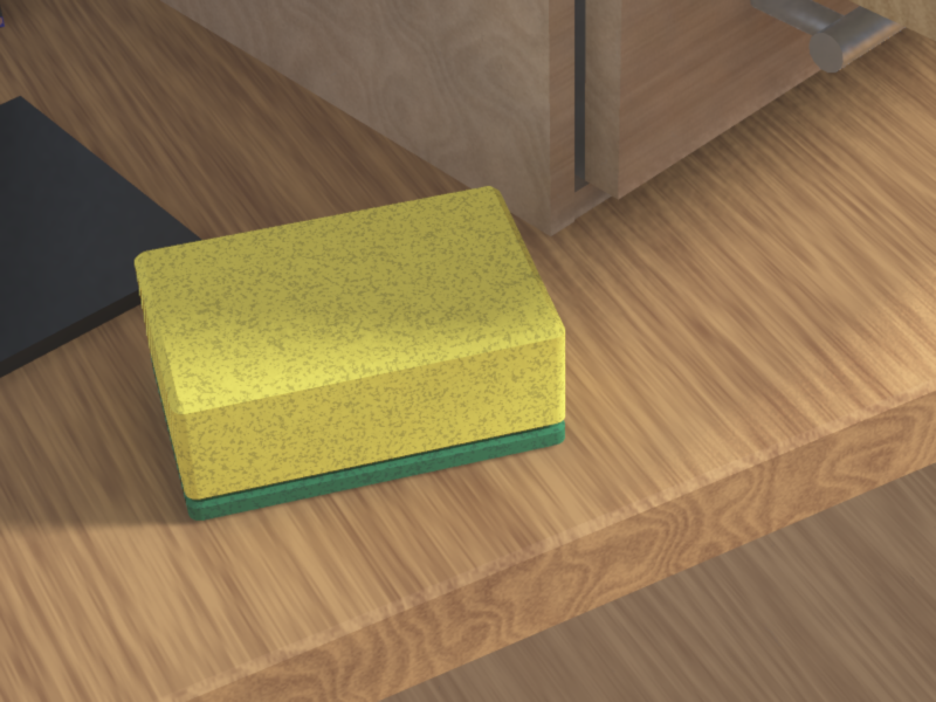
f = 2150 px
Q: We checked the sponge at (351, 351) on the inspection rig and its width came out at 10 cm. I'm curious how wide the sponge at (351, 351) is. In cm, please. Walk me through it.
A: True span = 10.0 cm (your figure)
No estimate is needed, so the answer is 10.0 cm.
